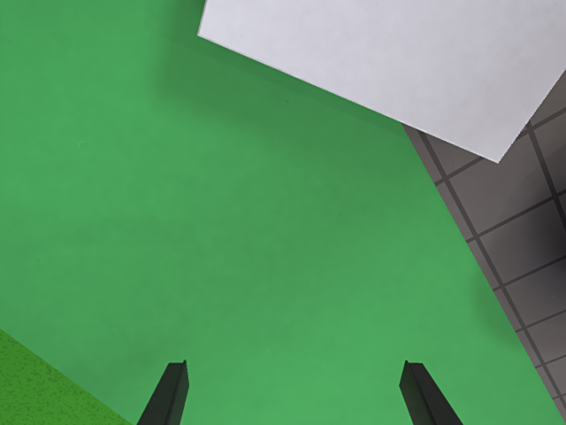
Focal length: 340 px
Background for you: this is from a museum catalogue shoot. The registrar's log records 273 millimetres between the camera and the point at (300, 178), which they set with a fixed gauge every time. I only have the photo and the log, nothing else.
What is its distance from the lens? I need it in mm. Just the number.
273
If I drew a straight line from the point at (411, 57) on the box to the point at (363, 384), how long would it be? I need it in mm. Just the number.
344
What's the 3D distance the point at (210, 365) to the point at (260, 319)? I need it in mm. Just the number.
87
